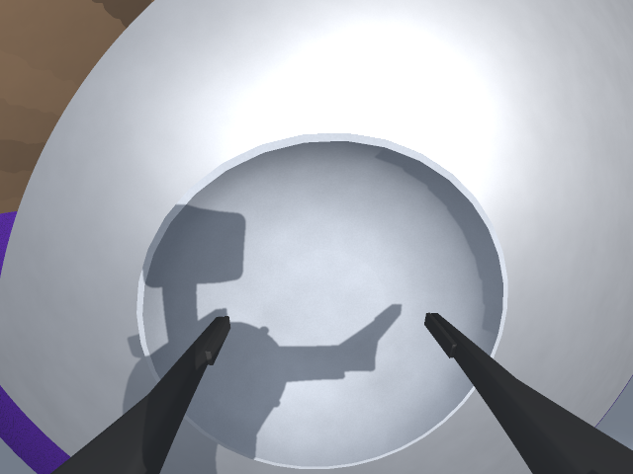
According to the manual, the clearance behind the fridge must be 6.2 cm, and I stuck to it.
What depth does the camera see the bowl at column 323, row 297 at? Depth: 14.8 cm.
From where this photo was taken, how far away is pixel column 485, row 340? Its depth is about 11.9 cm.
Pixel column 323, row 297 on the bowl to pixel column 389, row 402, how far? About 7.8 cm apart.
